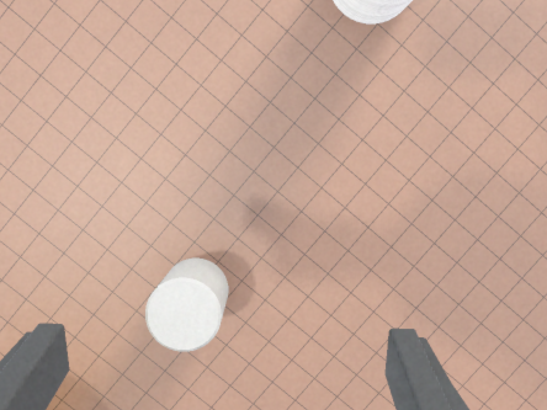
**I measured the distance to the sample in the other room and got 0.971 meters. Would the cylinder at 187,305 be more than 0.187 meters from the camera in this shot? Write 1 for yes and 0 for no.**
1

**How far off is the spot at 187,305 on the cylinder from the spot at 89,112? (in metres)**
0.104

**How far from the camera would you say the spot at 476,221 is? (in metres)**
0.266

